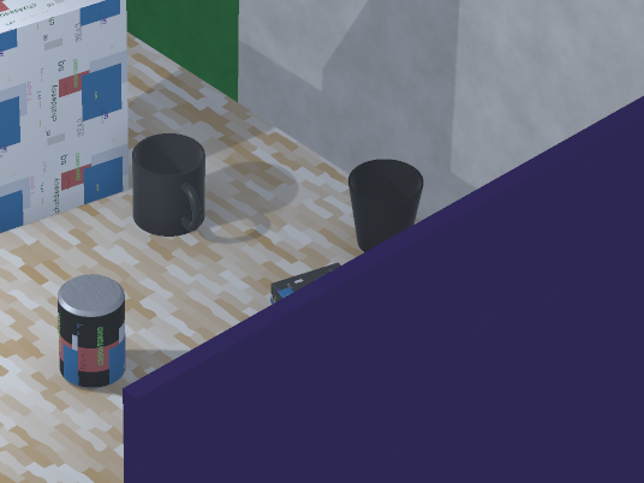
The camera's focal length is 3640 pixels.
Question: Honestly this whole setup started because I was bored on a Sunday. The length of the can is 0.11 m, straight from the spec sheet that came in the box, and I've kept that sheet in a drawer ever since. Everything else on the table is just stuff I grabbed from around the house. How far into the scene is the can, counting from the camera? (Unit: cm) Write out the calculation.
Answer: Actual size = 11.0 cm (your figure)
Edge pixels: (90, 274), (92, 387)
Apparent size = sqrt((92 - 90)^2 + (387 - 274)^2) = 113 px
Distance = focal length * actual size / apparent size = 3640 * 11.0 / 113 = 354.3 cm
